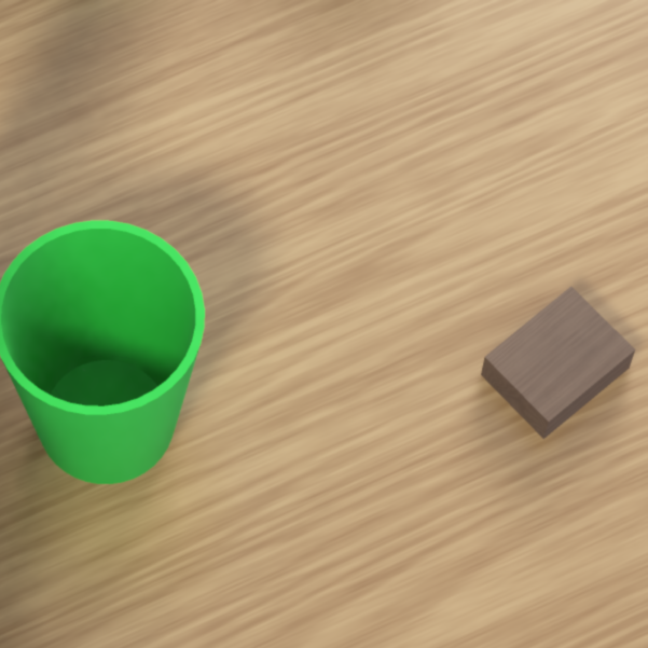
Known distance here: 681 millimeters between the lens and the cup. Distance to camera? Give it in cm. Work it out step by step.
Distance: about 68.1 cm (as stated)
There's nothing to calculate: the depth is 68.1 cm.
